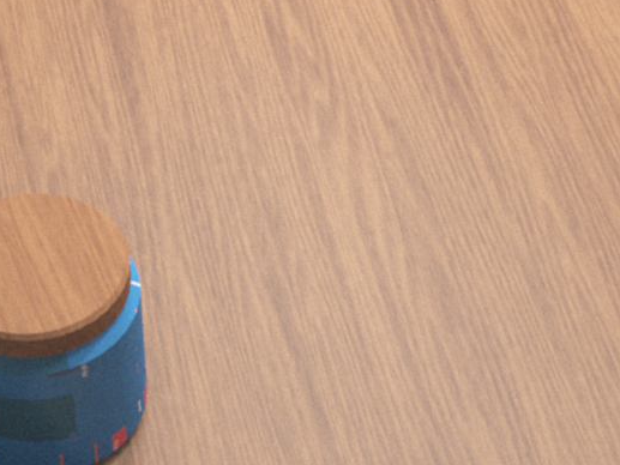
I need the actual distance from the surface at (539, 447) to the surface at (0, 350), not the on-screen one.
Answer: roughly 9.7 in
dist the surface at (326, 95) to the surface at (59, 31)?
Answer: roughly 6 in
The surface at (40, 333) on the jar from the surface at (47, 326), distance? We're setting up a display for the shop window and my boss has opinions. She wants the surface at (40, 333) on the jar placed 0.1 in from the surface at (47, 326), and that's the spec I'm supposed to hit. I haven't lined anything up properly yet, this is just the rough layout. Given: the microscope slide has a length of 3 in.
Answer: roughly 0.2 in
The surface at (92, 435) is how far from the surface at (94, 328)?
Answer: roughly 2.5 in
